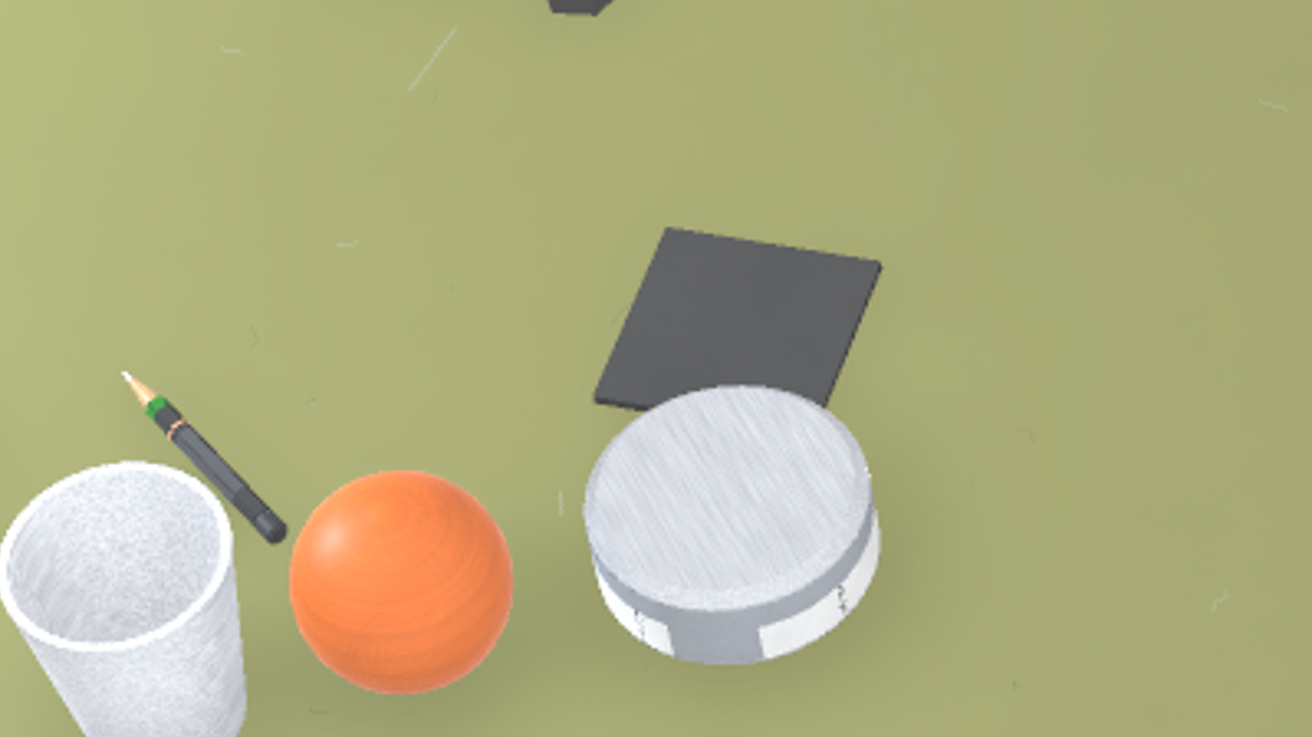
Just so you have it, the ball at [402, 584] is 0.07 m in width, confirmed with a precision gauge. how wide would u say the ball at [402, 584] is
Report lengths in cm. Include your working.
Physical size ≈ 7.0 cm, as given
So the width is 7.0 cm.
